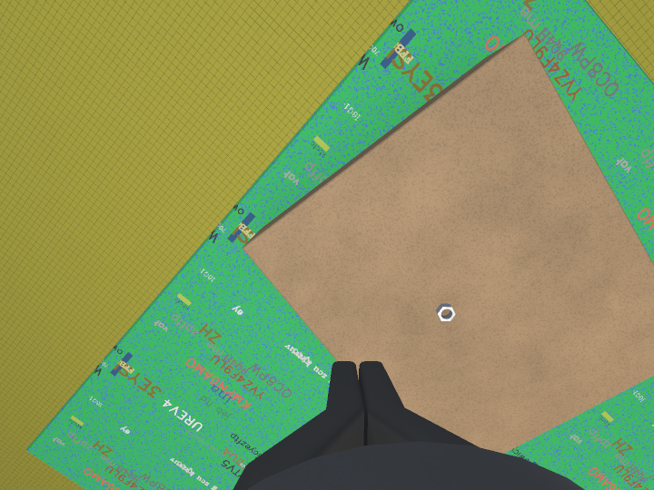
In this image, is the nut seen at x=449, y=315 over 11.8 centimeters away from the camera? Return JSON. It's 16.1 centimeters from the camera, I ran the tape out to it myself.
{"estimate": true}

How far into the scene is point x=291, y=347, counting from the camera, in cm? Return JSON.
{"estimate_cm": 21.3}

